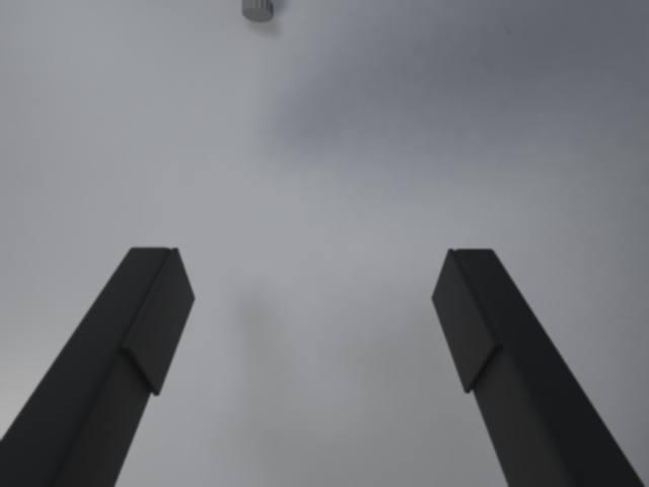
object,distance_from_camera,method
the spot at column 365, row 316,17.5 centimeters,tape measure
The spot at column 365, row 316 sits 17.5 centimeters from the camera.
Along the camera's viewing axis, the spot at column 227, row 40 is 13.3 centimeters out.
